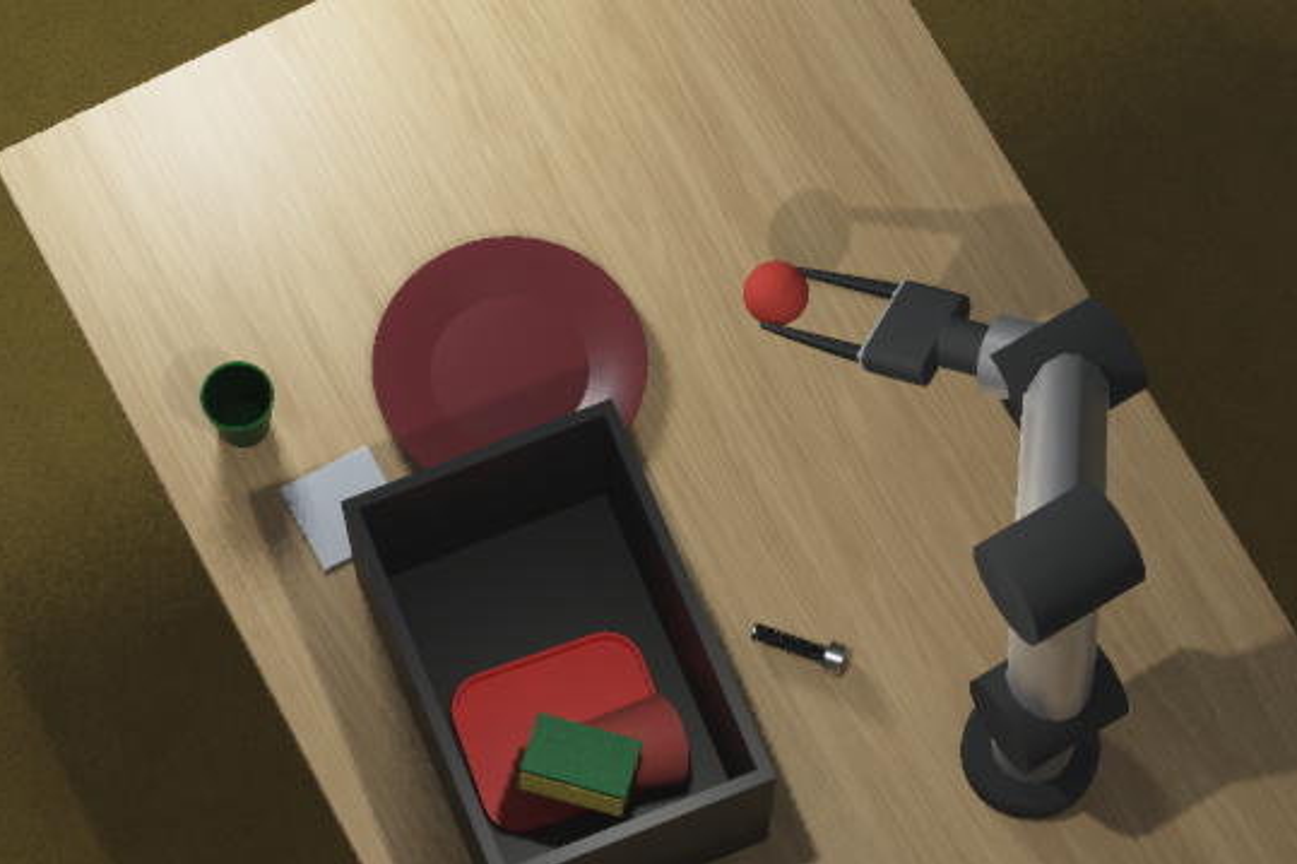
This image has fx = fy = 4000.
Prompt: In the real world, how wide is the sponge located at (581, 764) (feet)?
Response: Probably around 0.2 ft.

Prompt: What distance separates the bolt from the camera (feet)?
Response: The depth is 12.2 ft.

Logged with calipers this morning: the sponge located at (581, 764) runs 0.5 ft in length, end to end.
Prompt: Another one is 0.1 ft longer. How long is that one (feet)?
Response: That comes to 0.6 ft.

